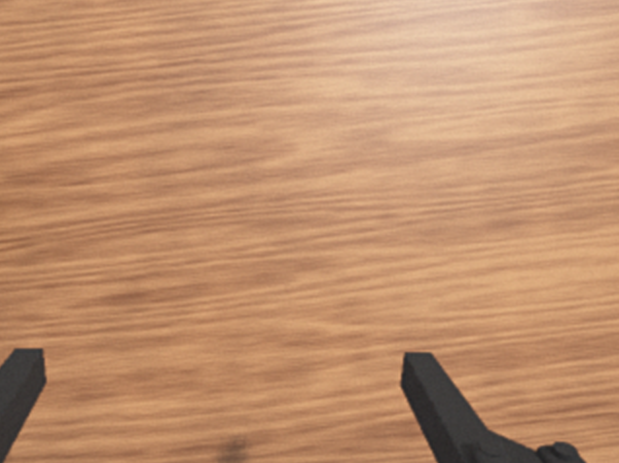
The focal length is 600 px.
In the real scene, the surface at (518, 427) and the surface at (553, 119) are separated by 14.5 cm, point to point.
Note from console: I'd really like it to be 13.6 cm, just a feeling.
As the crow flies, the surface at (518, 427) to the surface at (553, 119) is 14.5 cm.
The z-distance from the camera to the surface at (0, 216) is 26.4 cm.
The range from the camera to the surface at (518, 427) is 29.4 cm.
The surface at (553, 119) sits 29.4 cm from the camera.
